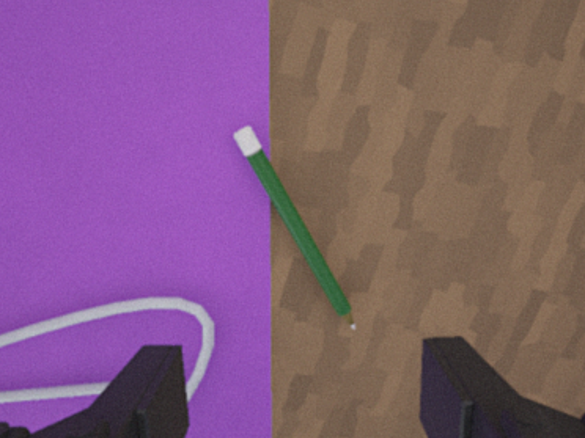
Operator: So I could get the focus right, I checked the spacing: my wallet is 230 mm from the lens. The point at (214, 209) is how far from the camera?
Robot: 216 mm
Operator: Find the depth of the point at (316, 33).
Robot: 195 mm
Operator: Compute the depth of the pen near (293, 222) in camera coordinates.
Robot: 210 mm
